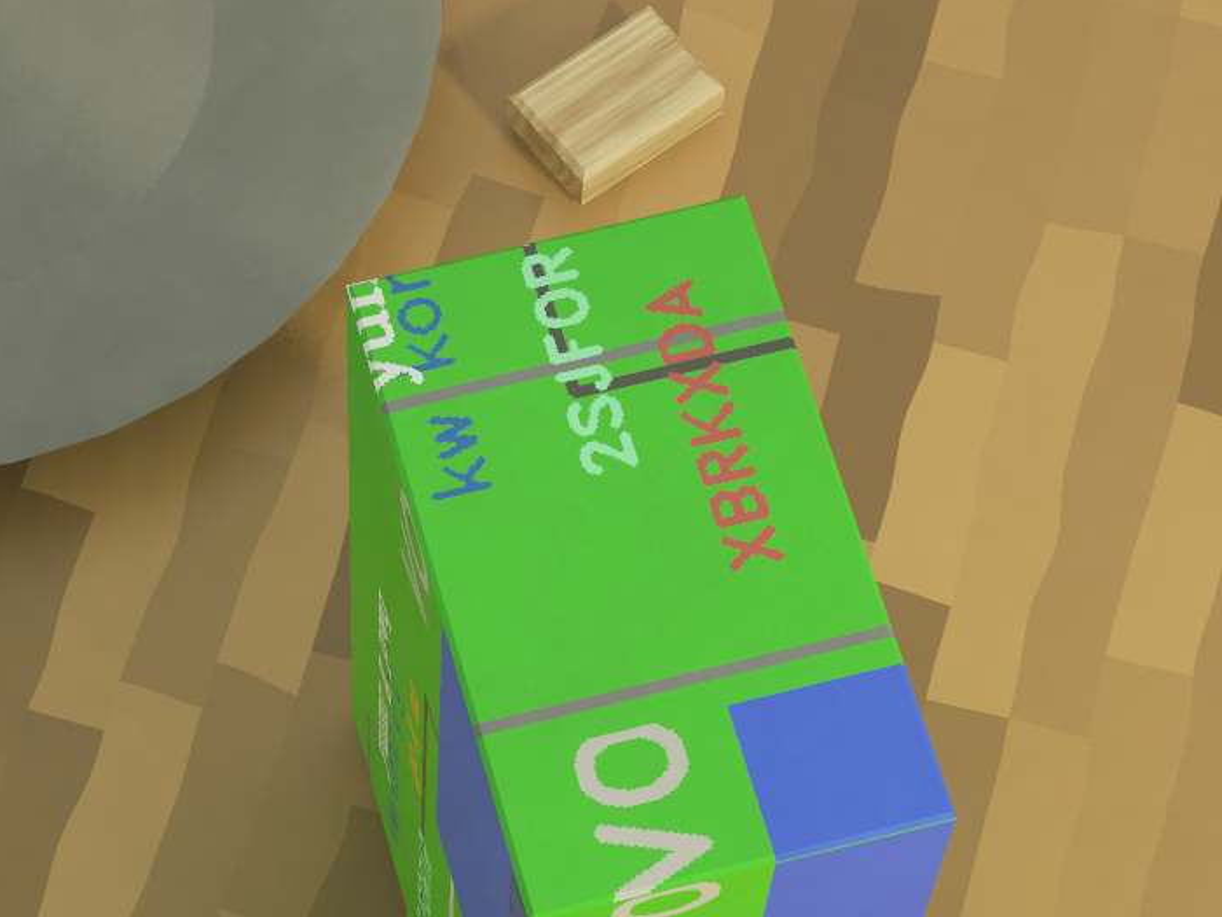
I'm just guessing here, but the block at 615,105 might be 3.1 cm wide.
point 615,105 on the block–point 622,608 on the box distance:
22.7 cm
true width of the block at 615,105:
2.4 cm
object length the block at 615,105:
3.5 cm
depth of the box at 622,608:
59.3 cm
